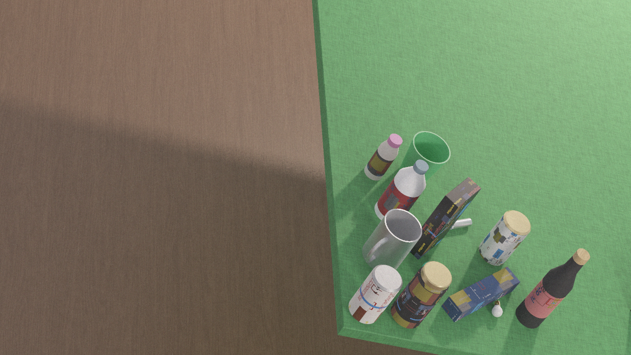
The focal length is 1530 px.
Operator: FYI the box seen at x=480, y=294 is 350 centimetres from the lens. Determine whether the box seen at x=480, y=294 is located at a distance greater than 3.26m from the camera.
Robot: Yep.
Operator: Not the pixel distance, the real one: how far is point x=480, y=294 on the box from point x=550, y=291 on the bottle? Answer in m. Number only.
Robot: 0.16
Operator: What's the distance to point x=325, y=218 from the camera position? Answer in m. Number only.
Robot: 4.66
